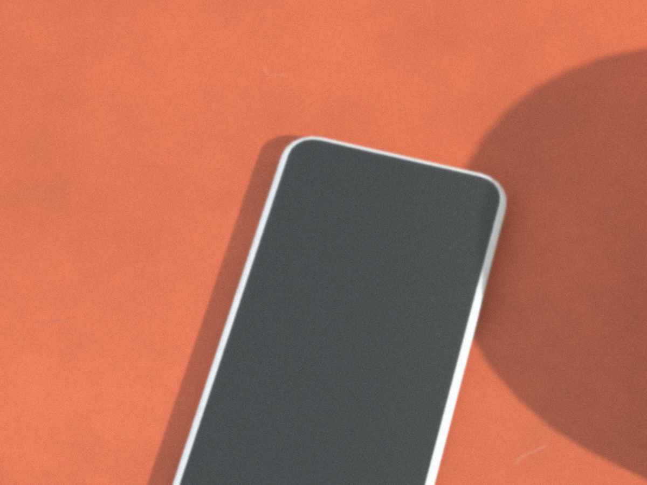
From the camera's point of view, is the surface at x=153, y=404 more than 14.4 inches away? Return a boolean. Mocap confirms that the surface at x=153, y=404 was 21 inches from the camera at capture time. True
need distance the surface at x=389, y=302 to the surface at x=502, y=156 2.2 inches
